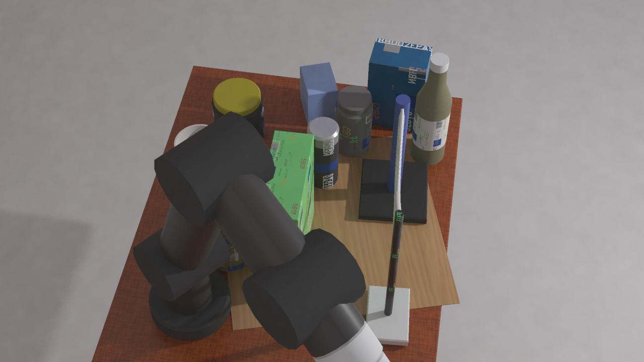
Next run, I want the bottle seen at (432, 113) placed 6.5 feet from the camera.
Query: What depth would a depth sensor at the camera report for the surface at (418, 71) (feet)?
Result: 5.5 feet.
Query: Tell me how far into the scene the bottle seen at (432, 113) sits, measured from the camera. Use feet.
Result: 5.4 feet.
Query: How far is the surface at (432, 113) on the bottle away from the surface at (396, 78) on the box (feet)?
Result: 0.3 feet.
